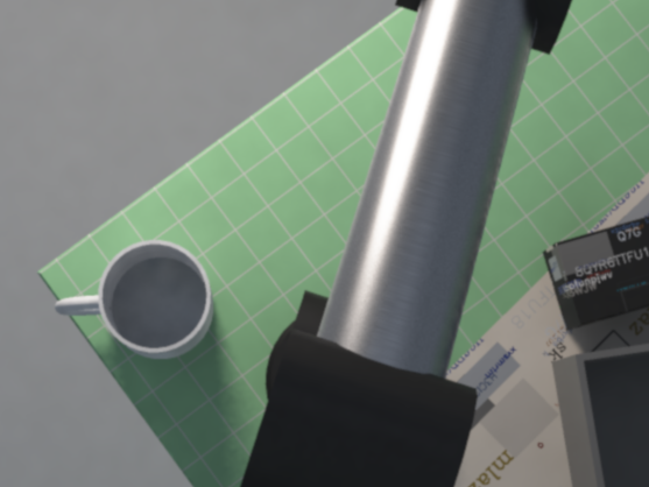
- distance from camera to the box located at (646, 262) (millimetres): 1572
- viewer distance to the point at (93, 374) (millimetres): 2553
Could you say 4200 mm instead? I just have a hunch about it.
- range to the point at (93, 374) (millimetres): 2553
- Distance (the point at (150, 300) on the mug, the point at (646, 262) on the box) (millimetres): 386
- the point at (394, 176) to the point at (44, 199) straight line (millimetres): 1508
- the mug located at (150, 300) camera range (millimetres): 1626
